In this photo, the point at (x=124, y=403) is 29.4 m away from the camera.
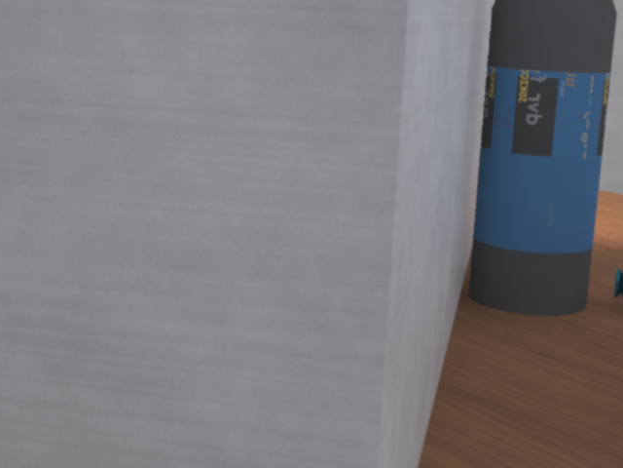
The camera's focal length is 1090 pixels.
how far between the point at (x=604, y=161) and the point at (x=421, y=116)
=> 484 cm.
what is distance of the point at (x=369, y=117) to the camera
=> 26.7 cm.
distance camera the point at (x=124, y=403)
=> It looks closer to 29.4 cm, so I'd double-check that 29.4 m.
